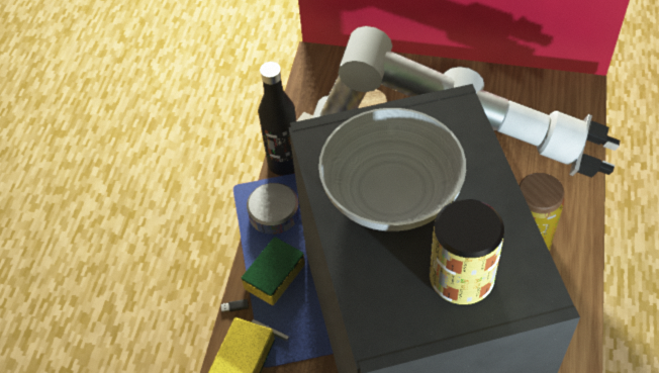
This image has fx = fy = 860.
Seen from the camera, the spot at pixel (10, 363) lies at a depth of 83.6 in.
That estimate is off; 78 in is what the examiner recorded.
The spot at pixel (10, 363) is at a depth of 78 in.
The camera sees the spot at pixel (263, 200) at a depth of 51.8 in.
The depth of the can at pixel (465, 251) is 32.2 in.
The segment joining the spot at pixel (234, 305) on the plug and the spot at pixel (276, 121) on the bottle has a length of 10.9 in.
